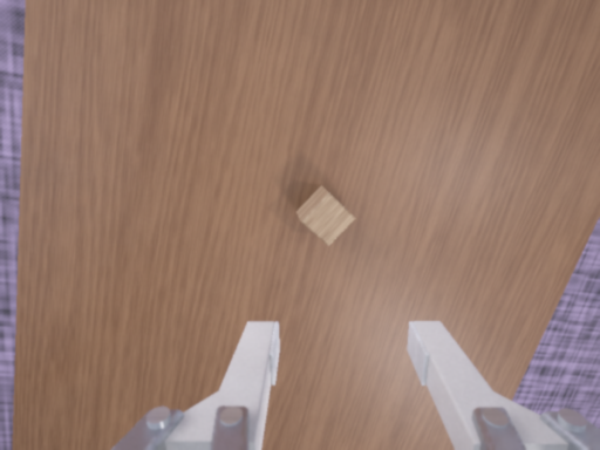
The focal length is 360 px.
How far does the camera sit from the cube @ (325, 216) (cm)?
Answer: 23.5 centimetres
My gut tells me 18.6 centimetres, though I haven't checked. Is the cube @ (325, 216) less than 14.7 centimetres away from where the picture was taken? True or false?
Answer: false
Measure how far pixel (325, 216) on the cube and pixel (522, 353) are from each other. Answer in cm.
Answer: 24.2 centimetres
